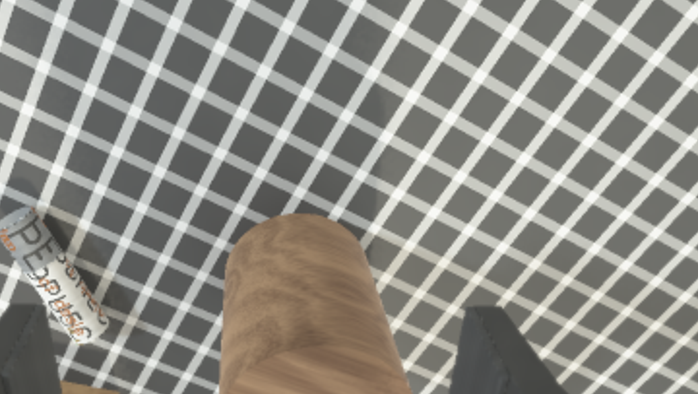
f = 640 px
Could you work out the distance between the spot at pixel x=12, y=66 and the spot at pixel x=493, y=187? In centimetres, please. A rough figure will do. 16 centimetres
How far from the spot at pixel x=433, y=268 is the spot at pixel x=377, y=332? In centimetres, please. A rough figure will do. 7 centimetres
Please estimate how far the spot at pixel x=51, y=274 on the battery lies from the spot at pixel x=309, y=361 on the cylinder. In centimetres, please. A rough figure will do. 10 centimetres
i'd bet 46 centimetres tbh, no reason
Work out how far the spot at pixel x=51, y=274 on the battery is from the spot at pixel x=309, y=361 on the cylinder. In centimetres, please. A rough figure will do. 10 centimetres
